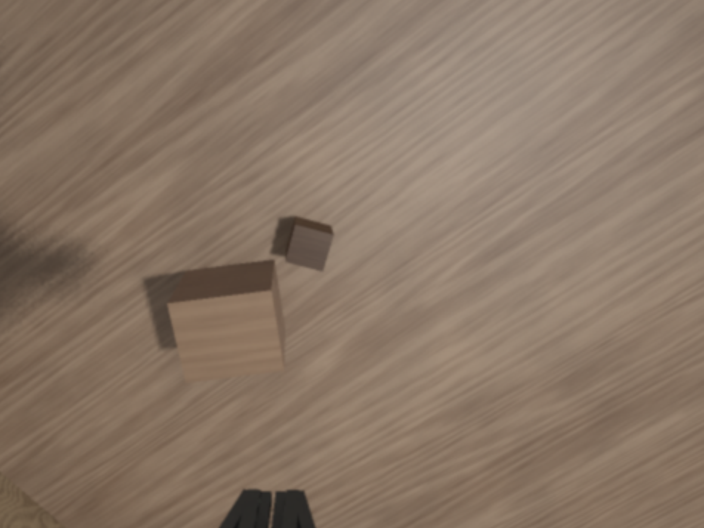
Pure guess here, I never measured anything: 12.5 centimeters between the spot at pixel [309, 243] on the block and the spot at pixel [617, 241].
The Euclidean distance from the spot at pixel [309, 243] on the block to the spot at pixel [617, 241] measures 20.1 centimeters.
